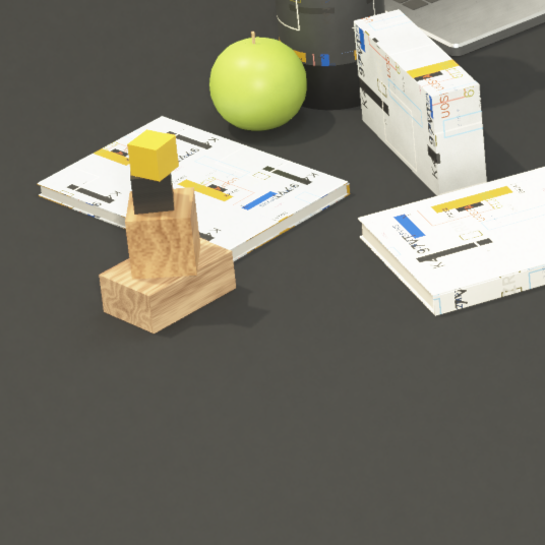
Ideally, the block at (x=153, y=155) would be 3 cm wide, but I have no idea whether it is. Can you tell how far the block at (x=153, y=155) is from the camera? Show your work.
Actual size ≈ 3.5 cm
Opposite edges: (129, 157), (177, 152)
Apparent size = sqrt((177 - 129)^2 + (157 - 152)^2) = 48 px
Focal length ≈ 4010 px
Distance = focal length * actual size / apparent size = 4010 * 3.5 / 48 = 292.4 cm
